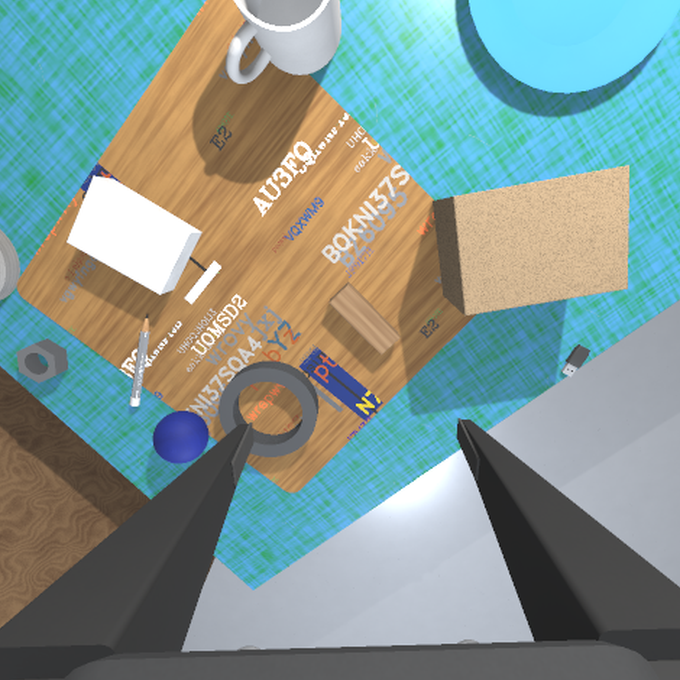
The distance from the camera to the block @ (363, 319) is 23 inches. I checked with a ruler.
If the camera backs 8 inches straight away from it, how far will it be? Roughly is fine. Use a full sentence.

That comes to 31 inches.

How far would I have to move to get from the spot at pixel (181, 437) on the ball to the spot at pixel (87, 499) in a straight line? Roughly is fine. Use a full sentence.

The segment joining the spot at pixel (181, 437) on the ball and the spot at pixel (87, 499) has a length of 17 inches.

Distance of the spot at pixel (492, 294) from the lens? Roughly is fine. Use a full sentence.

The spot at pixel (492, 294) has a depth from the camera of 18 inches.

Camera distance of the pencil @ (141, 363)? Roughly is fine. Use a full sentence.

The range from the camera to the pencil @ (141, 363) is 25 inches.

